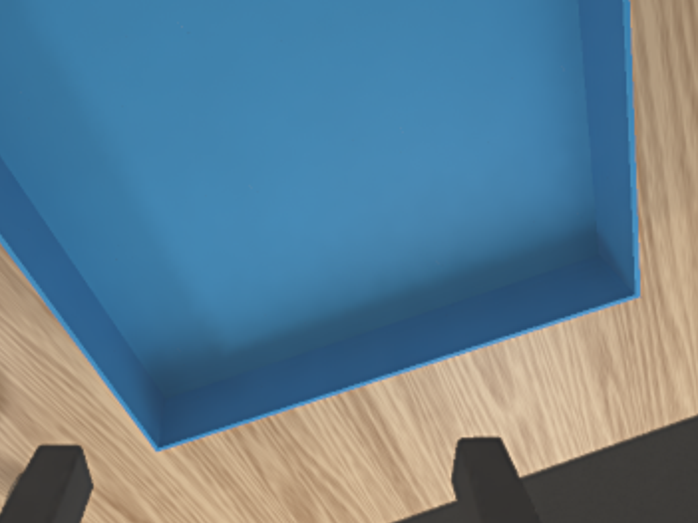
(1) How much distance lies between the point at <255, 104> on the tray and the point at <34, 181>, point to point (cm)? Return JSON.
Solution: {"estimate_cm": 11.1}
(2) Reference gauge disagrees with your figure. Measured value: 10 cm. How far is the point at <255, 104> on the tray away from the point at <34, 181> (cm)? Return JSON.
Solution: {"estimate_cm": 10}
